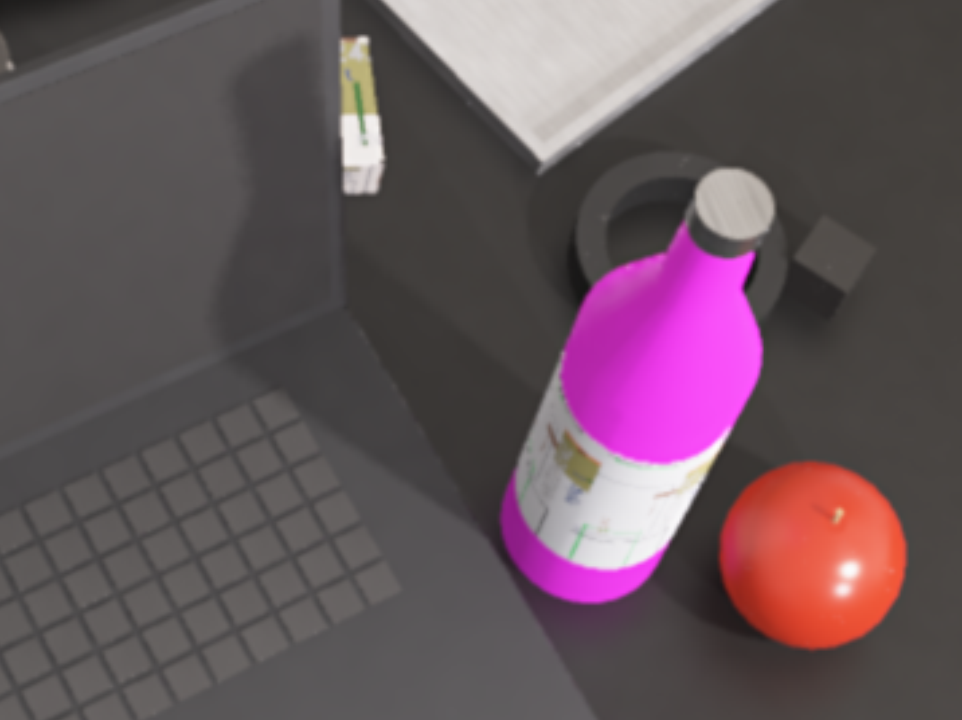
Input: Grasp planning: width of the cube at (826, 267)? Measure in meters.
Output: 0.031 m.
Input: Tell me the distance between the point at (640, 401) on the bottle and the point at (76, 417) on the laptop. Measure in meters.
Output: 0.288 m.
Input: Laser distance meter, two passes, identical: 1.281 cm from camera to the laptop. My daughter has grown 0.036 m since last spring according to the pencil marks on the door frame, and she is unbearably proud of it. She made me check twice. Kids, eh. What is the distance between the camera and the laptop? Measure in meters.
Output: I think there's been a mix-up: it looks like 1.281 m, not 1.281 cm.
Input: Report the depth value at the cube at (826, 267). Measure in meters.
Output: 1.376 m.
